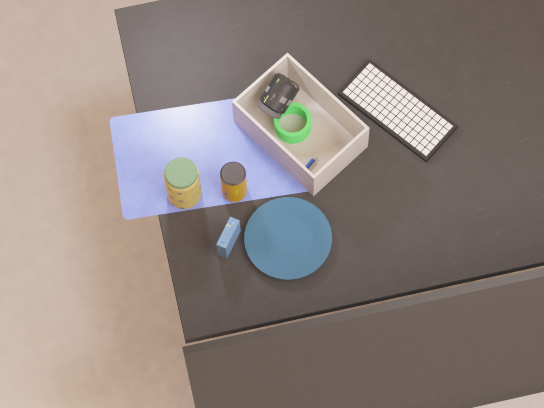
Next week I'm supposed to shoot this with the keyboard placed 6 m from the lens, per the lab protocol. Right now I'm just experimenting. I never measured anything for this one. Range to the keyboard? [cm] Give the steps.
Real span ≈ 30.1 cm
Edges: (353, 76), (442, 144)
Span in pixels = √((442 − 353)² + (144 − 76)²) = 112 px
Focal length ≈ 1710 px
Distance from the camera = focal length × real span ÷ span in pixels = 1710 × 30.1 ÷ 112 = 459.6 cm
